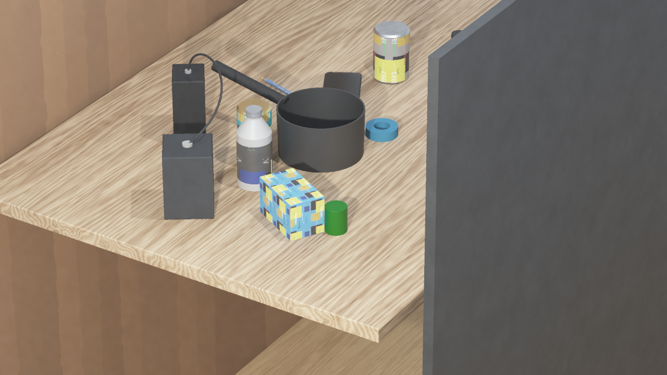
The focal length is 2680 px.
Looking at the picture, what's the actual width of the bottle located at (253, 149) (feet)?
0.2 feet
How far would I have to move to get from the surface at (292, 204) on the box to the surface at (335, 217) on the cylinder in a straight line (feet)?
0.3 feet
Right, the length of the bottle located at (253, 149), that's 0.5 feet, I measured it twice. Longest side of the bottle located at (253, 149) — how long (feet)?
0.5 feet
